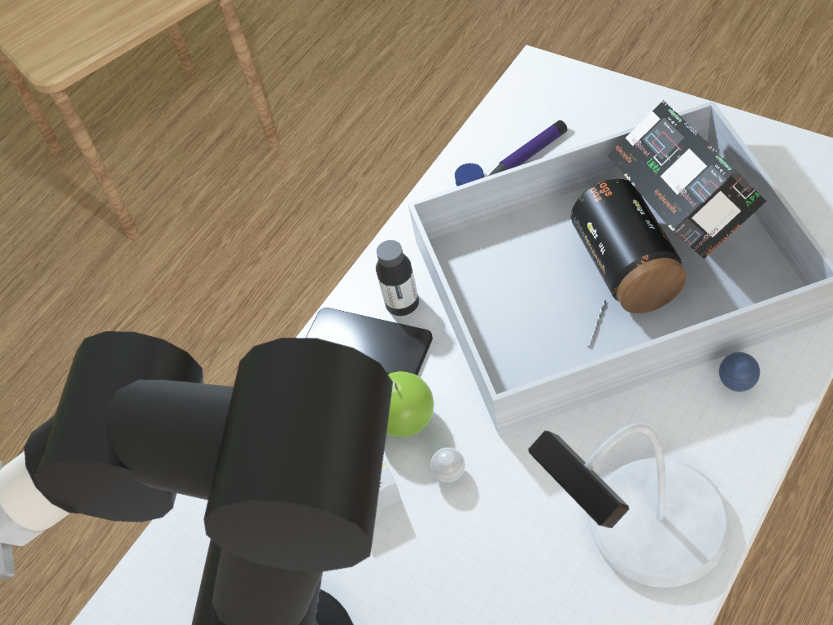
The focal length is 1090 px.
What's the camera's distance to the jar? Roughly 1.22 m
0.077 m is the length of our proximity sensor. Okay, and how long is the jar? Roughly 0.16 m
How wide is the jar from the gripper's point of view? Roughly 0.08 m
